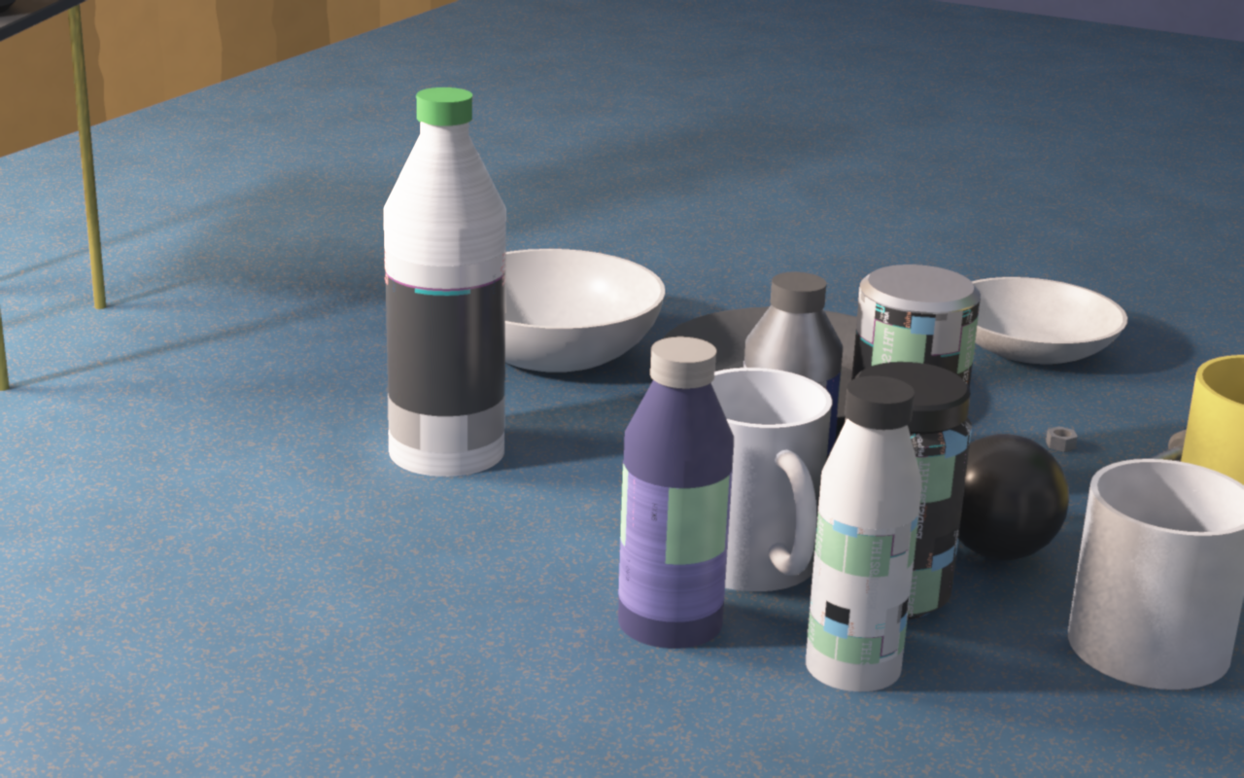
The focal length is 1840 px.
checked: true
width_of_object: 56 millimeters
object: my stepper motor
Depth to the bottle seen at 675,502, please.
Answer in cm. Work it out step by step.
Physical size ≈ 5.0 cm
Edge pixels: (623, 489), (730, 496)
Size in the image = √((730 - 623)² + (496 - 489)²) = 107 px
Depth = focal length × physical size / size in the image = 1840 × 5.0 / 107 = 86.0 cm
